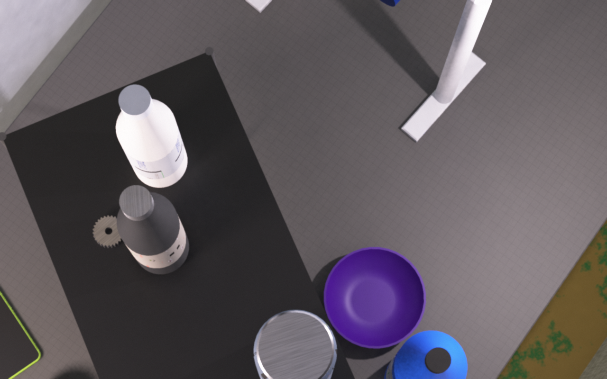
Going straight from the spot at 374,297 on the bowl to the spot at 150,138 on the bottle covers 0.67m.
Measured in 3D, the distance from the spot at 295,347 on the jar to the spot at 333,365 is 0.04m.
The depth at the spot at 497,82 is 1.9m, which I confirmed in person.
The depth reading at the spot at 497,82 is 1.9m.
